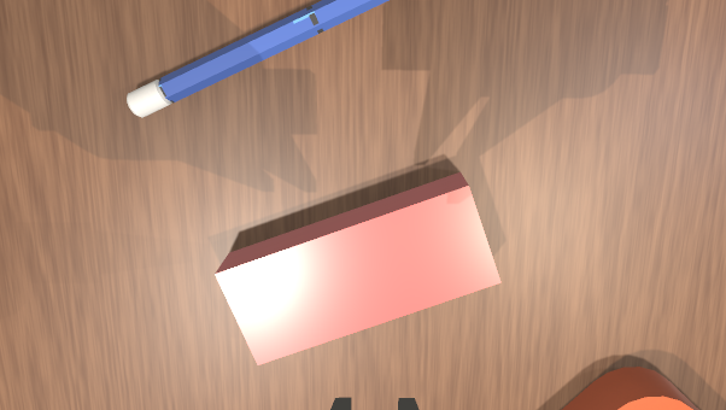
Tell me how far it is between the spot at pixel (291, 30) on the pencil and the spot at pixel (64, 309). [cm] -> About 14.1 cm.
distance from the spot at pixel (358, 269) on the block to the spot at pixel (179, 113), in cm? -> About 8.5 cm.
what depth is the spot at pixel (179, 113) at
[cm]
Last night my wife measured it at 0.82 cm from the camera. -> 0.82 cm can't be right. It looks like about 20.4 cm.
